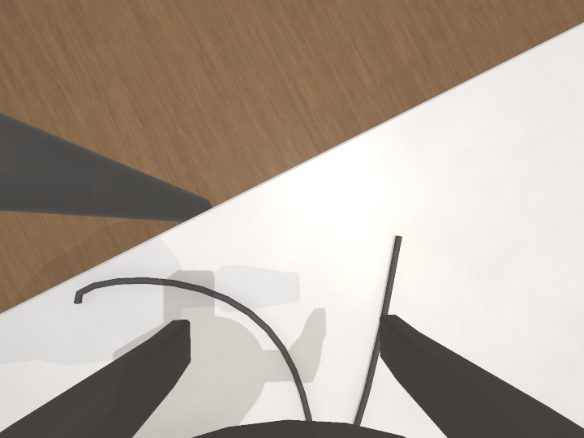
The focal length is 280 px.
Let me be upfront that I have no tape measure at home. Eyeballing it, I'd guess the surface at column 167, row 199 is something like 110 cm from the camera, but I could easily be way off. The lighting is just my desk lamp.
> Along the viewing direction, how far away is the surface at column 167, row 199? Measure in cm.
57
